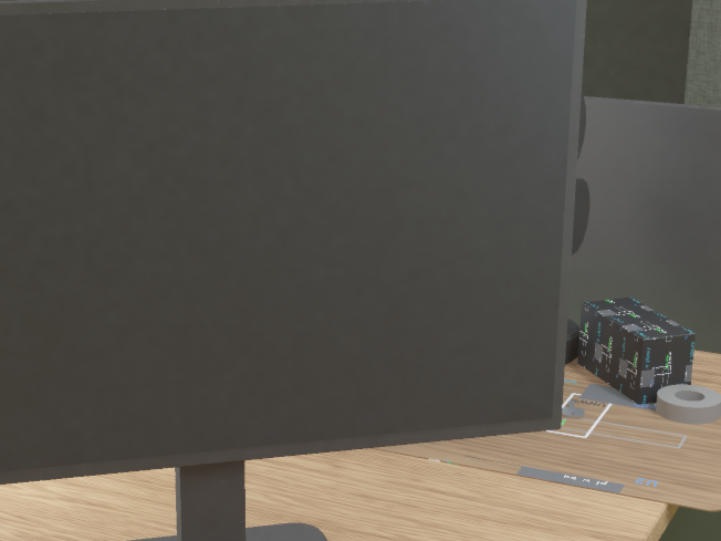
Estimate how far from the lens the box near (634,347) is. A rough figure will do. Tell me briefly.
Maybe 1.7 m.
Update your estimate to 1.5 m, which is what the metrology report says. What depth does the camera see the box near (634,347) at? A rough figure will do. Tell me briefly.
Depth: 1.5 m.
